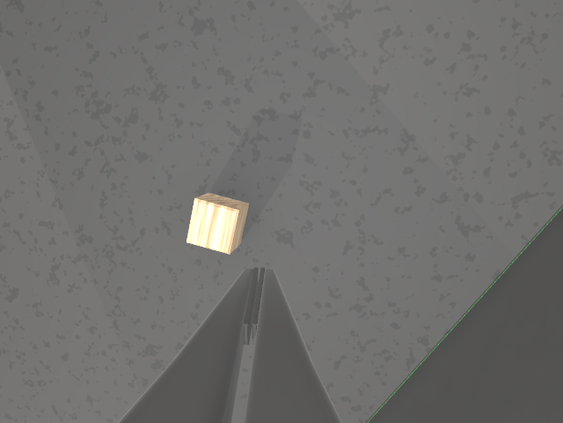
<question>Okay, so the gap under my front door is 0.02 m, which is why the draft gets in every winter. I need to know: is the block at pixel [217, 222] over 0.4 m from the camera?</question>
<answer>No.</answer>
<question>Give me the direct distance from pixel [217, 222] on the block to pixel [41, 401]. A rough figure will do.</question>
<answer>0.22 m.</answer>
